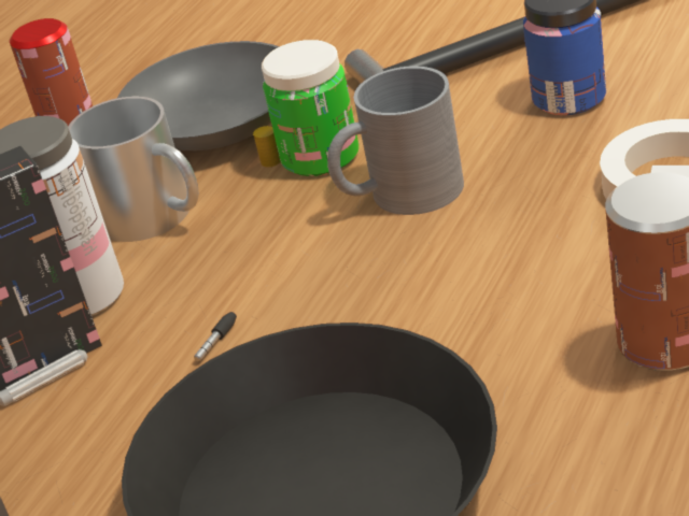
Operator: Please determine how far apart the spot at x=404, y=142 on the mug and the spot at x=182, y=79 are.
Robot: about 34.7 cm
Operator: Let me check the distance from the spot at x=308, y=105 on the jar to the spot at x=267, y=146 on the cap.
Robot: about 7.8 cm
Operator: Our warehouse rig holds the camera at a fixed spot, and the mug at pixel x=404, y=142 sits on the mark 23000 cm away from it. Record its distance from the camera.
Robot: I think there's been a mix-up: it looks like 112 cm, not 23000 cm.
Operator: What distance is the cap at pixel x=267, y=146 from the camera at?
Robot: about 124.9 cm
